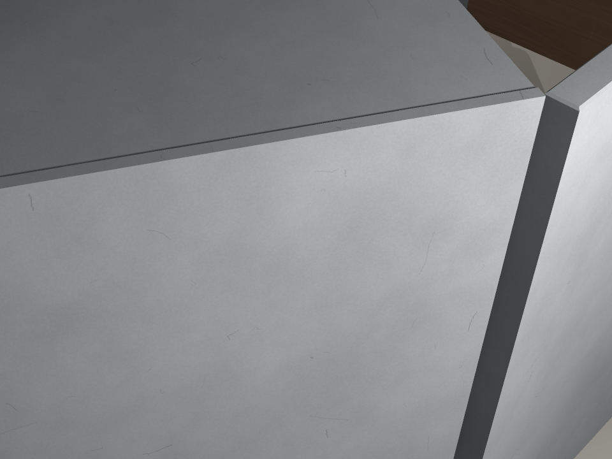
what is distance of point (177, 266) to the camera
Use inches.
About 16.3 inches.
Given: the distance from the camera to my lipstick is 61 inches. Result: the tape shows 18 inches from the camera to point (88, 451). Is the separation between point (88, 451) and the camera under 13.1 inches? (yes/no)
No.
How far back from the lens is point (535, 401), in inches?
About 22.3 inches.
